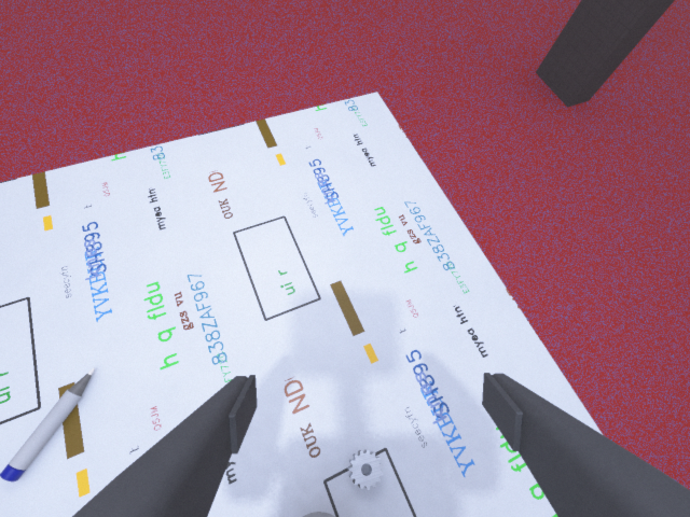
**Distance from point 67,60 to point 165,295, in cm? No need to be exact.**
150 cm

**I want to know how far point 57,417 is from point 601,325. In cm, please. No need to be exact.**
127 cm

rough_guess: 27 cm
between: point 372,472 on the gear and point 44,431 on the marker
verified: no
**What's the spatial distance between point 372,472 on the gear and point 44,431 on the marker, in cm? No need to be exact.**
28 cm

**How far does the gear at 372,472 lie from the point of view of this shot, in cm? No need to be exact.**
31 cm

